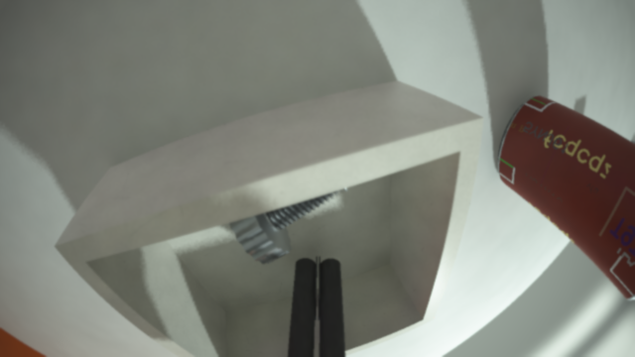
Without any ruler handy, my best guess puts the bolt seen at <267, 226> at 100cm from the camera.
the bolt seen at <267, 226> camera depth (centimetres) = 8.5
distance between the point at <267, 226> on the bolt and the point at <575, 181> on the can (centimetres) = 13.9
